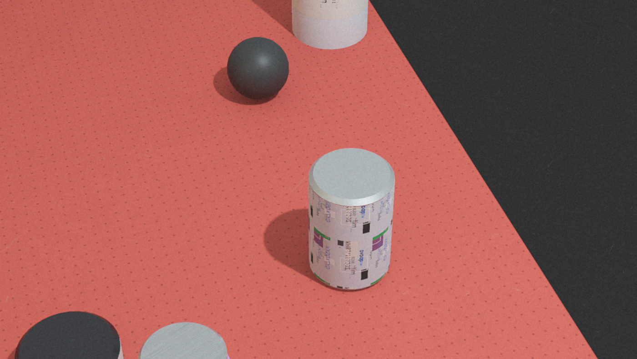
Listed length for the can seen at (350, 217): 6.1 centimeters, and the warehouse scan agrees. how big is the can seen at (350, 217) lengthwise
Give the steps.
Actual size = 6.1 cm (your figure)
There's nothing to calculate: the length is 6.1 cm.
